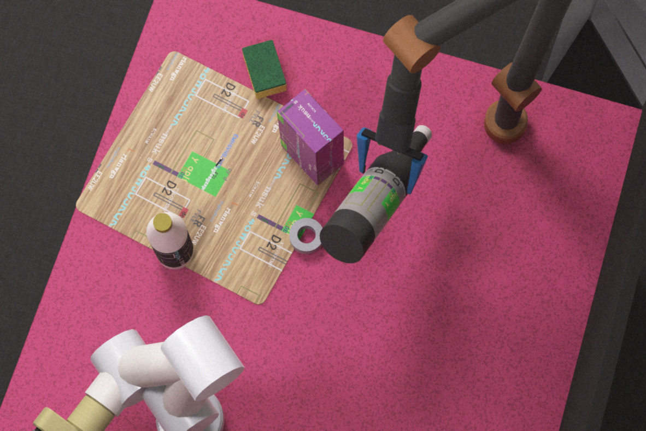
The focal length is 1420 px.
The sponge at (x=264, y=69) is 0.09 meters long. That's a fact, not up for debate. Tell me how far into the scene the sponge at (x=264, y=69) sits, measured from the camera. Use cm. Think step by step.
True size = 9.0 cm (given)
Edges: (256, 44), (272, 94)
Size in pixels = sqrt((272 - 256)**2 + (94 - 44)**2) = 52 px
Distance from the camera = focal length * true size / size in pixels = 1420 * 9.0 / 52 = 245.8 cm
